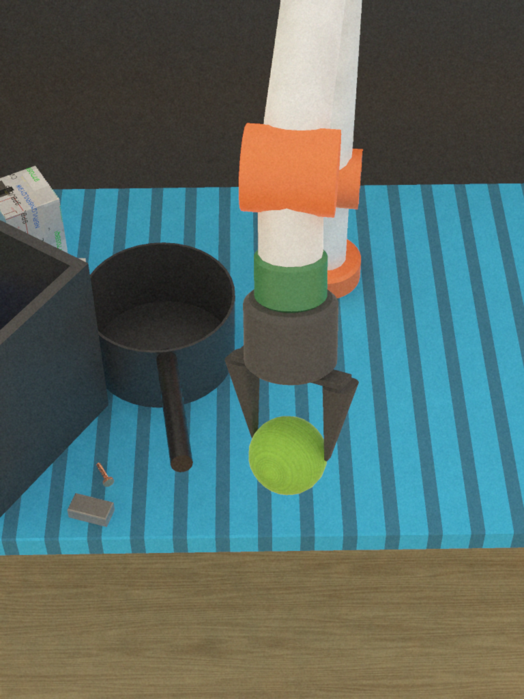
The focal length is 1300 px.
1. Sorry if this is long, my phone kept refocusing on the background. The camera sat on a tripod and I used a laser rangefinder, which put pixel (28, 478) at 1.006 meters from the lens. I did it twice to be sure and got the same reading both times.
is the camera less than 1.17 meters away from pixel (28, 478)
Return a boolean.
True
